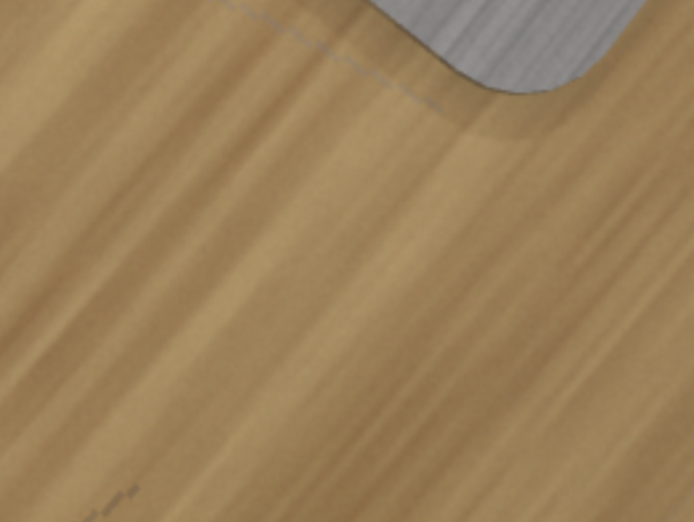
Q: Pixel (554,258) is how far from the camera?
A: 17 centimeters
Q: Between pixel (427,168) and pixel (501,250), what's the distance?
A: 1 centimeter
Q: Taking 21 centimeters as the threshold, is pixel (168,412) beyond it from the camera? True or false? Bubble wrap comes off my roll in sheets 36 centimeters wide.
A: false
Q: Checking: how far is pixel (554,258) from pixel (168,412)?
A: 4 centimeters
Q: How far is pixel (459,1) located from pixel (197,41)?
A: 3 centimeters
